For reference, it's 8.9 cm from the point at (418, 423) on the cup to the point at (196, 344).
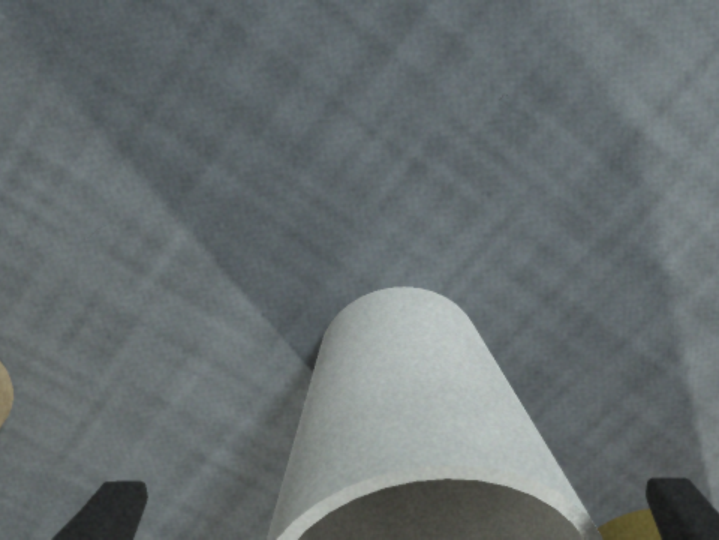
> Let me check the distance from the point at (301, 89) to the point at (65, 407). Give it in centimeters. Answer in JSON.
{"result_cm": 11.2}
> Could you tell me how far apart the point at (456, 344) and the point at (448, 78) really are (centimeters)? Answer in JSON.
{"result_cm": 6.2}
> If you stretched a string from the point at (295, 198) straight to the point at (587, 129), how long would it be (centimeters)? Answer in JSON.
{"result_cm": 7.4}
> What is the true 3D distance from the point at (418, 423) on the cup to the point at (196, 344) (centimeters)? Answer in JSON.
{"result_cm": 8.9}
